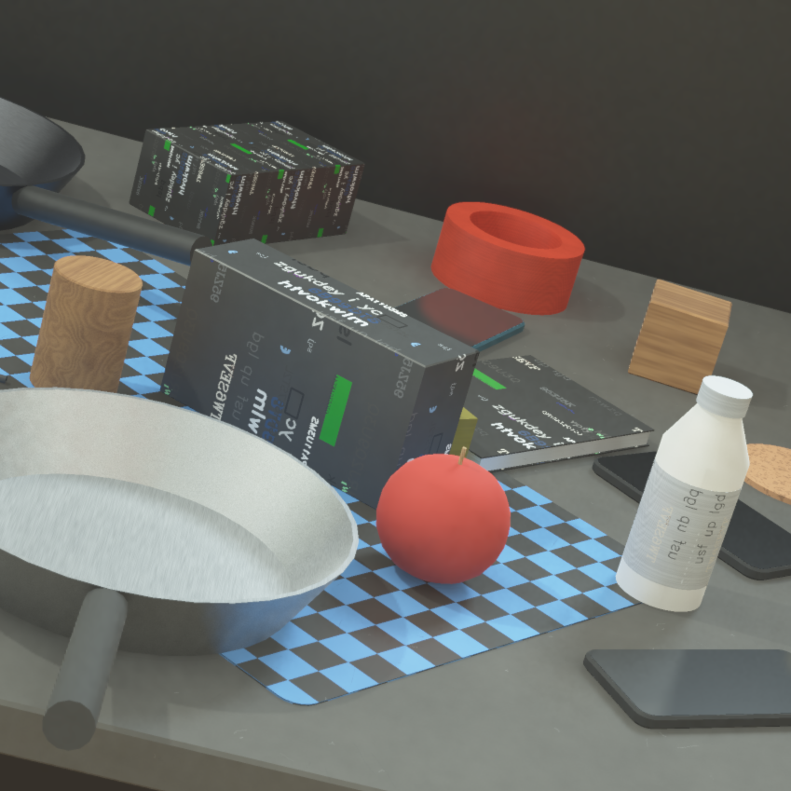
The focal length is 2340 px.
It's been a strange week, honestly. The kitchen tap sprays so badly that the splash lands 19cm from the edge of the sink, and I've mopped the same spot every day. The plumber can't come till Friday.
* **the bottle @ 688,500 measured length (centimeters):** 14
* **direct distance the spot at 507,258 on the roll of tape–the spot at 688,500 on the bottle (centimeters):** 48
